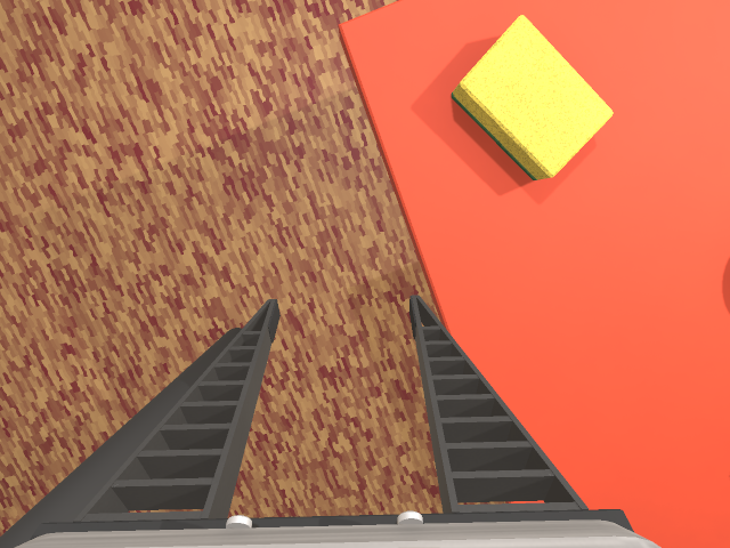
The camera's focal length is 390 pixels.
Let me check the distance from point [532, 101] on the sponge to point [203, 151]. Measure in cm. Approximately 99.8 centimetres.
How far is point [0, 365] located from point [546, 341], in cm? approx 150.3 centimetres
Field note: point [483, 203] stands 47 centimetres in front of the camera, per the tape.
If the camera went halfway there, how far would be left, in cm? It works out to 23.5 centimetres.
